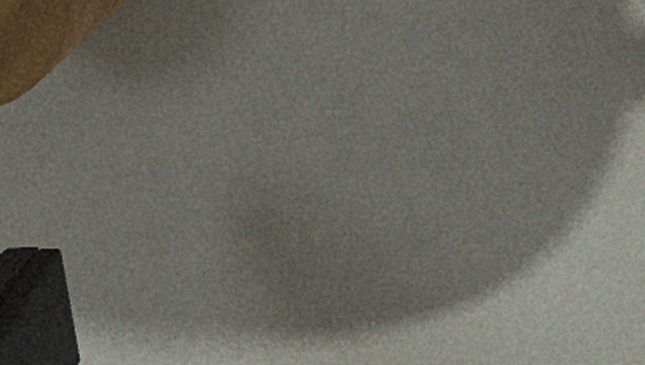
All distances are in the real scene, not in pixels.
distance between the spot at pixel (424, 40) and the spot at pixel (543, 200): 1.1 inches
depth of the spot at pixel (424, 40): 5.8 inches
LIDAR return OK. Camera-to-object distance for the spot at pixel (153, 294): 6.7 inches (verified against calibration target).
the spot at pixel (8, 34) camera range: 4.6 inches
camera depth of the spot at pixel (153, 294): 6.7 inches
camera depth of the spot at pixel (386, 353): 6.7 inches
